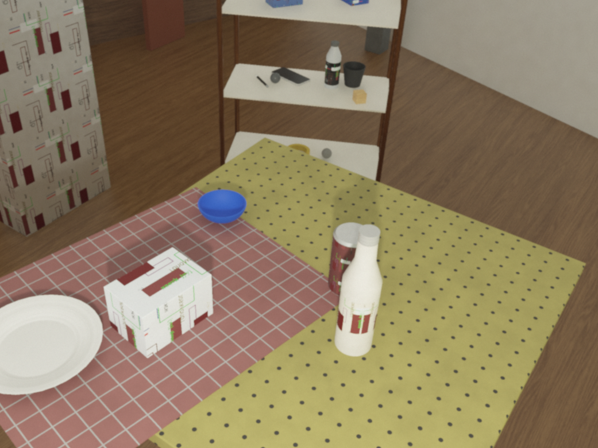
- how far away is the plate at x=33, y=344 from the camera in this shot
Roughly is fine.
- Estimated at 101 centimeters.
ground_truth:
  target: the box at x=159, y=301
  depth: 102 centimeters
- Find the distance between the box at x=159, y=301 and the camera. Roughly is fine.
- According to the information above, 102 centimeters.
